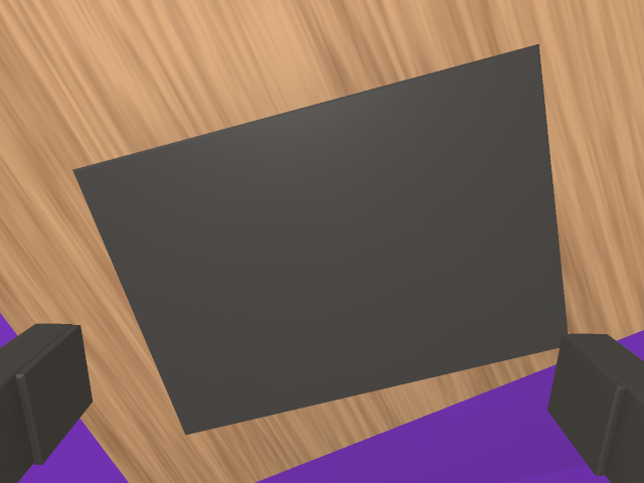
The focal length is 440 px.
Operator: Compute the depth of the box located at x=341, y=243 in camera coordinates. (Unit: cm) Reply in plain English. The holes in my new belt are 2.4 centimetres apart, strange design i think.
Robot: In camera coordinates, the box located at x=341, y=243 has a depth of 18 centimetres.
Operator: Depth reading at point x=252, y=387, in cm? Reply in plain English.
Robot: In camera coordinates, point x=252, y=387 has a depth of 19.9 centimetres.
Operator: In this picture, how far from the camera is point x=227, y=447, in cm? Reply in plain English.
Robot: Relative to the camera, point x=227, y=447 sits at a depth of 28 centimetres.
